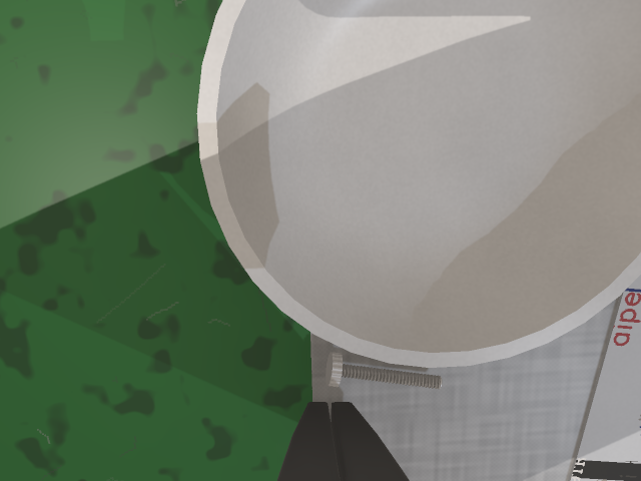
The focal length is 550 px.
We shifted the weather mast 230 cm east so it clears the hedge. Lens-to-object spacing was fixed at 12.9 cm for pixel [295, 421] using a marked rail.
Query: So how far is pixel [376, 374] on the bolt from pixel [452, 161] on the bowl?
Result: 4.8 cm
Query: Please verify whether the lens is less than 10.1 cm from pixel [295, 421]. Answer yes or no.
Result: no
